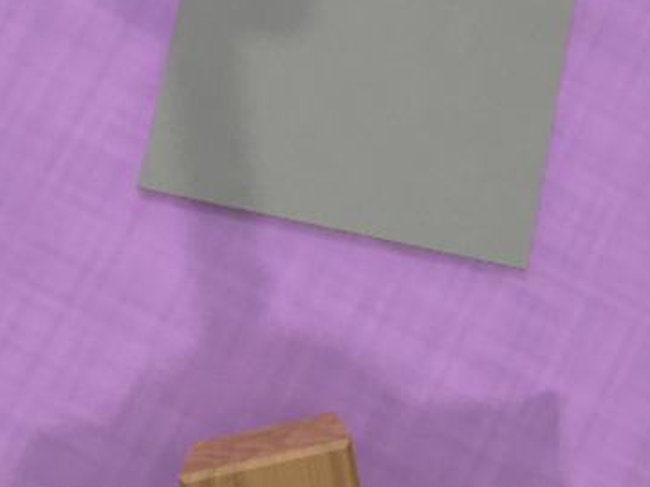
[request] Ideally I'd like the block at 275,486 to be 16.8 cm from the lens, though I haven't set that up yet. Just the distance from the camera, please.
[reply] Roughly 17 cm.
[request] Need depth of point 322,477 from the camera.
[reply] Roughly 17.1 cm.
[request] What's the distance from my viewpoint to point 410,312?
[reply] Roughly 21.2 cm.
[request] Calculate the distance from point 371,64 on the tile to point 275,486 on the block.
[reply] Roughly 11.1 cm.
